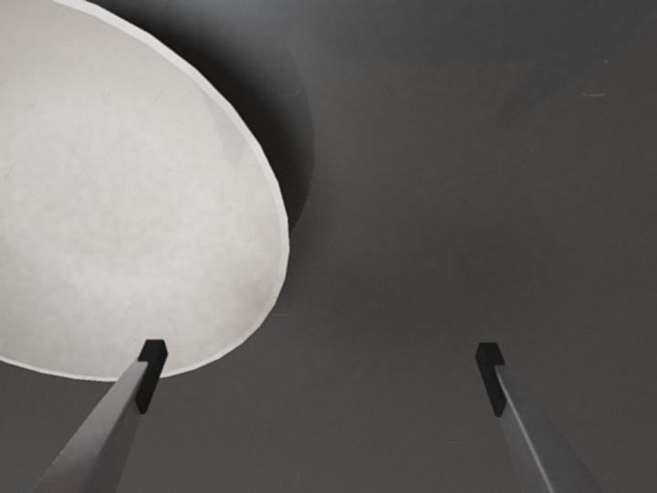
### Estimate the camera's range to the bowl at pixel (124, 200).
Roughly 0.206 m from the viewpoint.

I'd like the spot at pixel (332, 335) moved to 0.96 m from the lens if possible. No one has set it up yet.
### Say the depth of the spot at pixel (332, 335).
About 0.269 m.

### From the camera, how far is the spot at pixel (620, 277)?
The spot at pixel (620, 277) sits about 0.249 m away.

